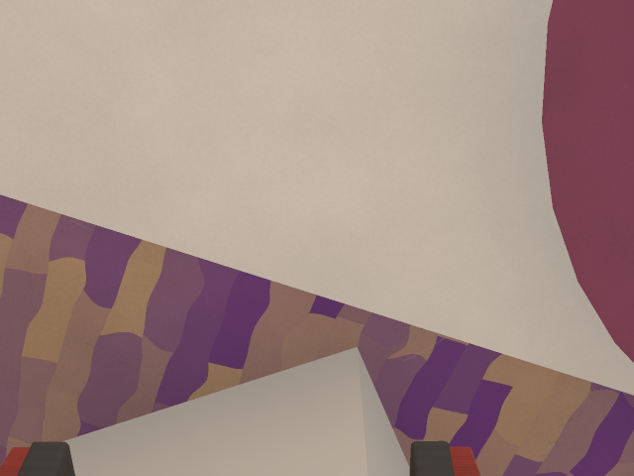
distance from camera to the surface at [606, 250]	183 millimetres.
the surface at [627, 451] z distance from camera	237 millimetres.
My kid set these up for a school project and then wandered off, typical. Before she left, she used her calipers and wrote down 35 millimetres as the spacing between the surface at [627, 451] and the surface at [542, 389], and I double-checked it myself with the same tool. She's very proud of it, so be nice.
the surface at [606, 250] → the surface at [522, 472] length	86 millimetres.
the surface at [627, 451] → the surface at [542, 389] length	35 millimetres.
